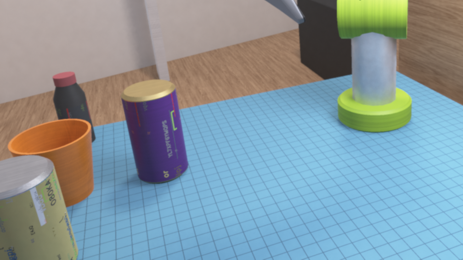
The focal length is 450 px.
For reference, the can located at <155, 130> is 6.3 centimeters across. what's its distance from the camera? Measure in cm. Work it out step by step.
True span = 6.3 cm (your figure)
Opposite edges: (129, 136), (181, 126)
Span in pixels = sqrt((181 - 129)^2 + (136 - 126)^2) = 53 px
Distance = focal length * true span / span in pixels = 450 * 6.3 / 53 = 53.5 cm
